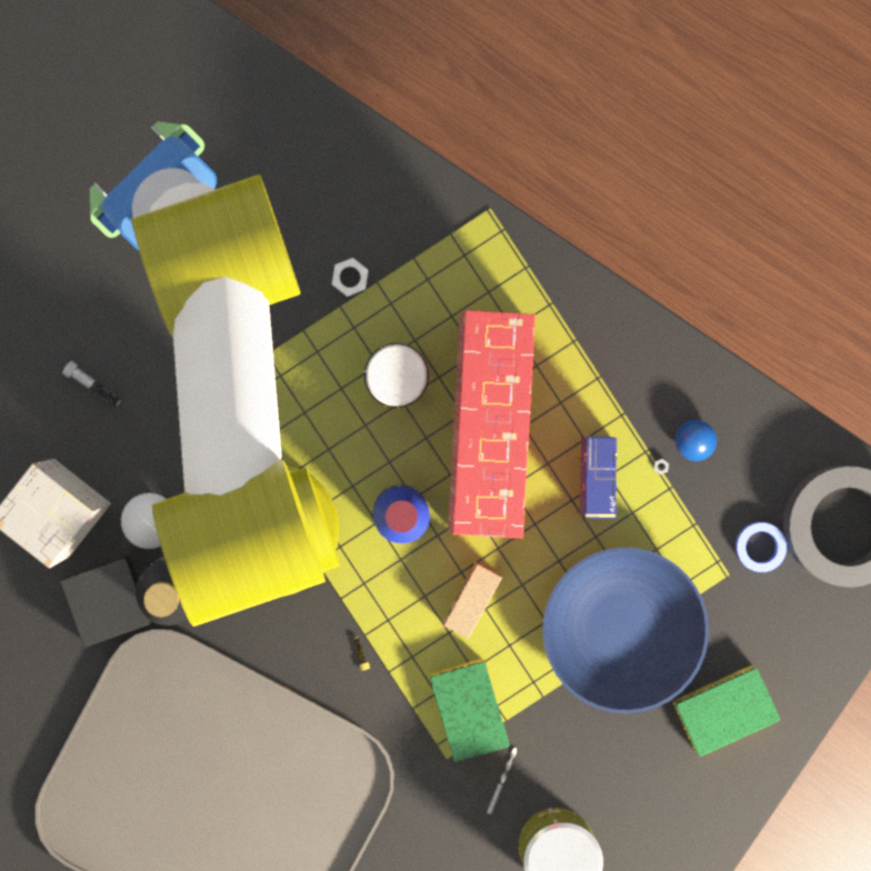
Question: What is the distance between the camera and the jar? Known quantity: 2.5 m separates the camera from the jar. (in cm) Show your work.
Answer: Distance from the camera = 250.0 cm (as stated)
There's nothing to calculate: the depth is 250.0 cm.
